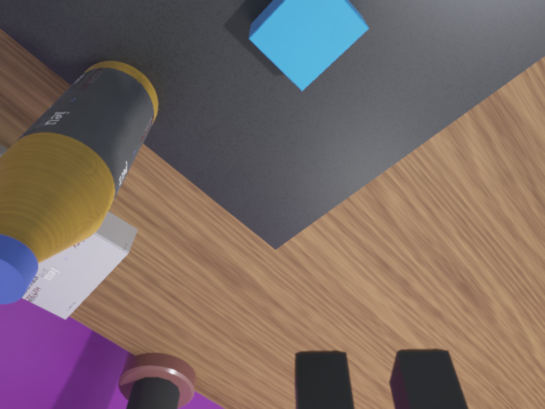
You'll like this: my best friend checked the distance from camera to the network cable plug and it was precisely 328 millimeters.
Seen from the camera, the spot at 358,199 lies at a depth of 411 millimeters.
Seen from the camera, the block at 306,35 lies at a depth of 293 millimeters.
